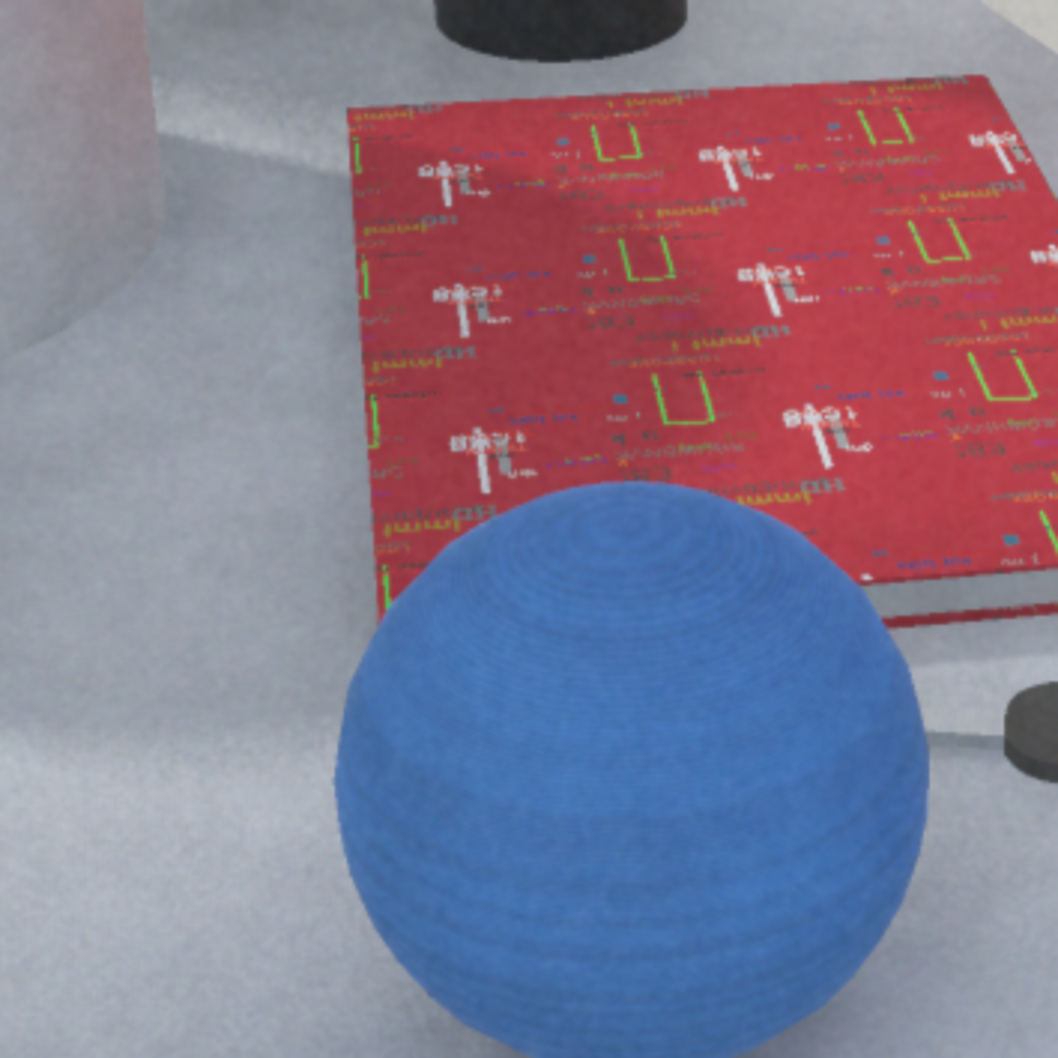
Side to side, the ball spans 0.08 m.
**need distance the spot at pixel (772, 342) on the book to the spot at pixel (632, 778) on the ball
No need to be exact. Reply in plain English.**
A string stretched from the spot at pixel (772, 342) on the book to the spot at pixel (632, 778) on the ball would measure 0.24 m.

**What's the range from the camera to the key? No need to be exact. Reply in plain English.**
The key has a depth from the camera of 0.46 m.

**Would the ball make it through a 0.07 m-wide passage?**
no

